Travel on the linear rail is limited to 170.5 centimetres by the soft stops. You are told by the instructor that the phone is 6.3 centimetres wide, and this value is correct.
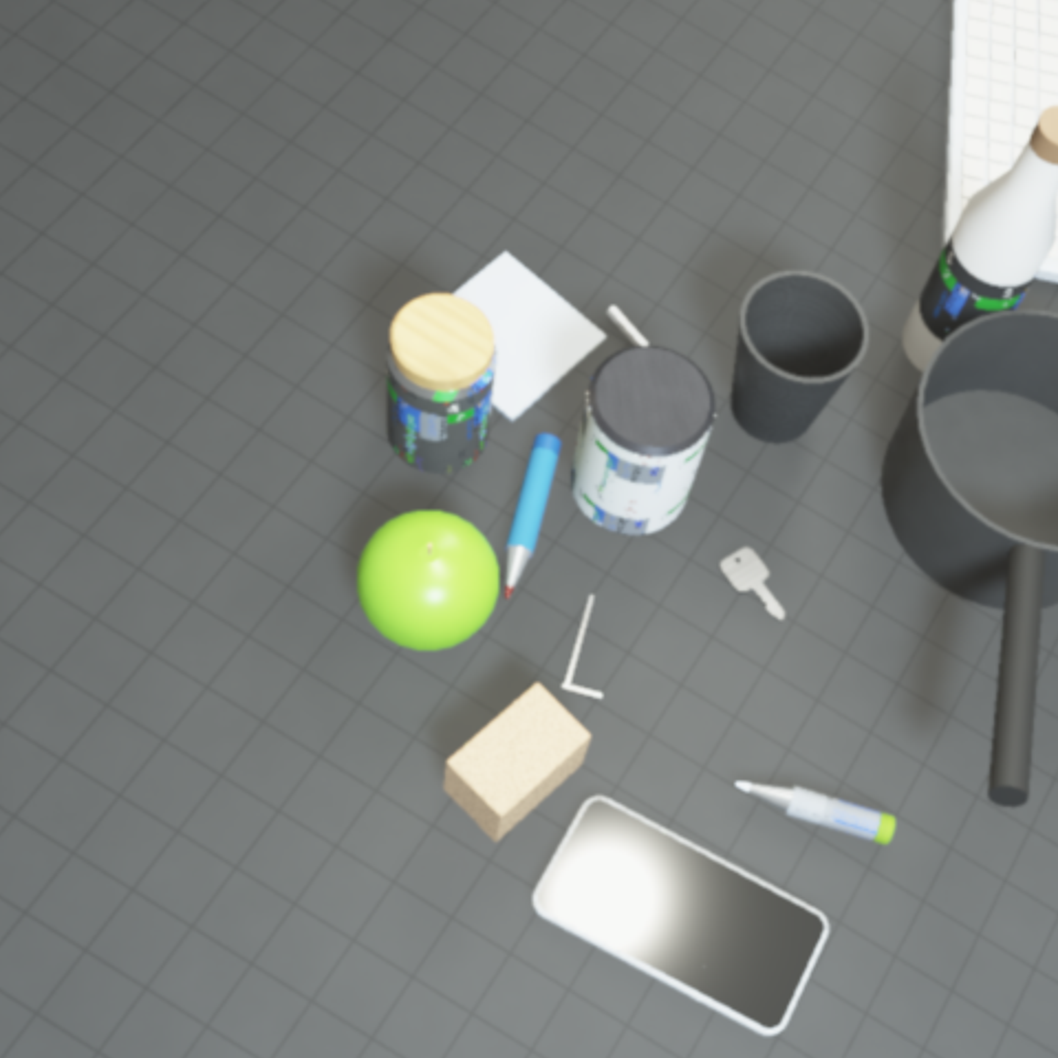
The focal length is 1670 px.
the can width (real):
6 centimetres.
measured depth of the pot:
94.9 centimetres.
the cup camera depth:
91.9 centimetres.
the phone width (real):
6.3 centimetres.
